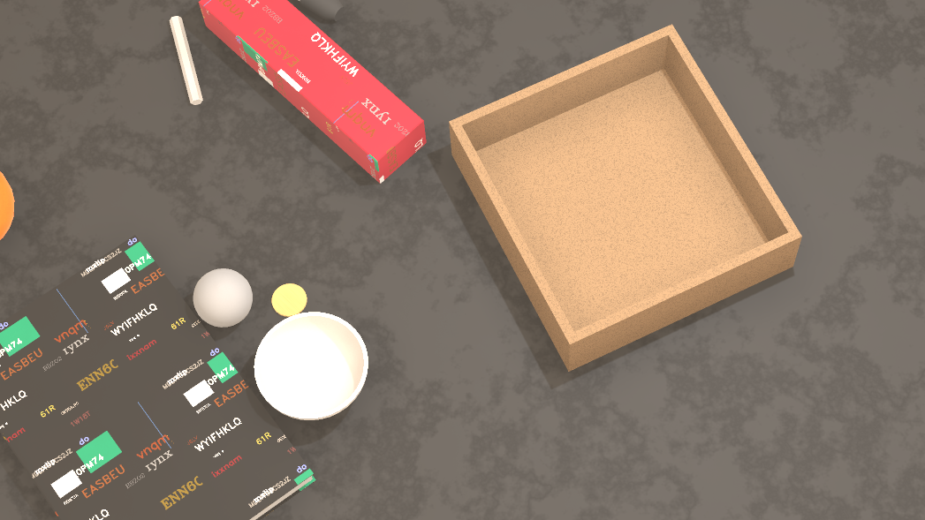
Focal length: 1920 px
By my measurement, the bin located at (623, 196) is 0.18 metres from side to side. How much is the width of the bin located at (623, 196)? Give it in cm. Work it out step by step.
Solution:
Physical size = 18.0 cm (from the question)
No estimate is needed, so the answer is 18.0 cm.
